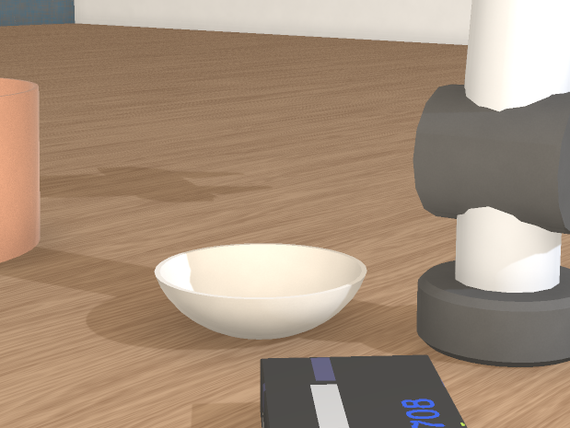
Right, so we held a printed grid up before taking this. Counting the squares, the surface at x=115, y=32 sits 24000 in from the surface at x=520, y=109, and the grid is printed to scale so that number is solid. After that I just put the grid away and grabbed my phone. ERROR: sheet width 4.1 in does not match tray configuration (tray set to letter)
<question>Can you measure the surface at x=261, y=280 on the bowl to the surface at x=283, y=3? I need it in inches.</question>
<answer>roughly 111.7 in</answer>
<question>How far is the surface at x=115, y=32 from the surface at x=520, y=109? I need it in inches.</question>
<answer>Roughly 121.3 in. The 24000 in figure must have the wrong number or unit.</answer>
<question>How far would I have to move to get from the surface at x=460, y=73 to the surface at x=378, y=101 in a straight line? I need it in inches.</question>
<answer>roughly 21 in</answer>
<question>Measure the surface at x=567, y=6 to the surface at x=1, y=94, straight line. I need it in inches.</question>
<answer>roughly 19.1 in</answer>
